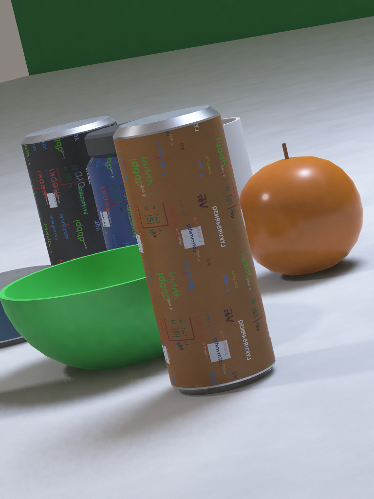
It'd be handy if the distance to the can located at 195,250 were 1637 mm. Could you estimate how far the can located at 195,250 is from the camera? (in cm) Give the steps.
Real size ≈ 5.2 cm
Endpoints: (142, 264), (248, 239)
Apparent size = √((248 − 142)² + (264 − 239)²) = 109 px
Focal length ≈ 1570 px
Depth = focal length × real size / apparent size = 1570 × 5.2 / 109 = 74.9 cm
